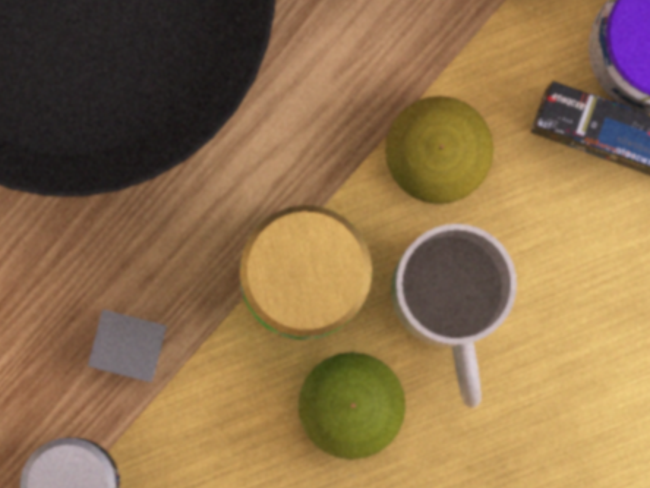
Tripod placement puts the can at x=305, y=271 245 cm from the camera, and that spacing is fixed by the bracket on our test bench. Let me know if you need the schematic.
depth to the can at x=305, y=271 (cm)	245
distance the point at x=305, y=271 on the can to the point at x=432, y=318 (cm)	11
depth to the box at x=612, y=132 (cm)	249
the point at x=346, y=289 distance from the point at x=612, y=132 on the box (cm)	15
